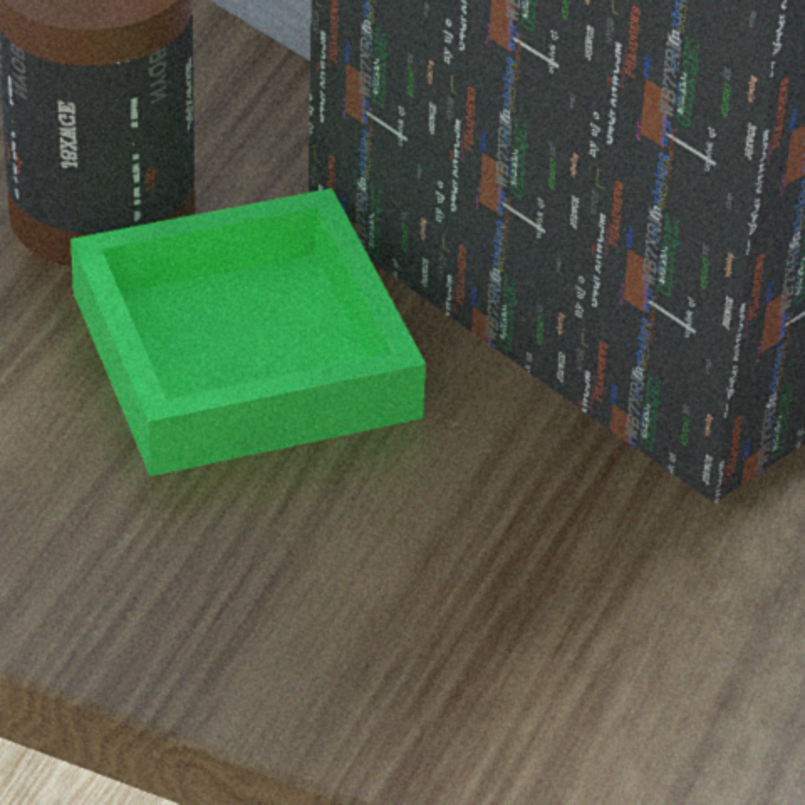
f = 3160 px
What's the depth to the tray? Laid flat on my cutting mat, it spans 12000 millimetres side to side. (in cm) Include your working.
12000 millimetres can't be right, so I'll go by the picture.
Actual size ≈ 9.2 cm
Edges: (103, 359), (389, 298)
Size in the image = √((389 - 103)² + (359 - 298)²) = 292 px
Distance from the camera = focal length · actual size / size in the image = 3160 · 9.2 / 292 = 99.6 cm
